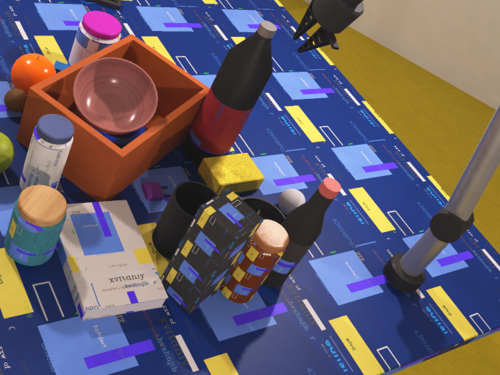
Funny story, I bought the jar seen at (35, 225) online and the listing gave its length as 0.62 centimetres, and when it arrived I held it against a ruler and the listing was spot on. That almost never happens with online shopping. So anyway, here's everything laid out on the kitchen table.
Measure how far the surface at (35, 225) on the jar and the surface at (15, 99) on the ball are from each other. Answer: 34 centimetres
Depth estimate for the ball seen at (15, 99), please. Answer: 123 centimetres
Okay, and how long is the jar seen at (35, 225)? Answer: About 12 centimetres, going by the photo. Is 0.62 centimetres a typo?
